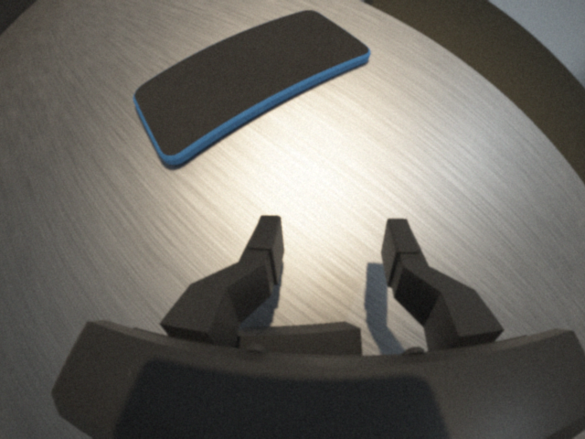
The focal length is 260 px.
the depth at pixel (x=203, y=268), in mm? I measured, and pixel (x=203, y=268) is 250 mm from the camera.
250 mm from the camera.
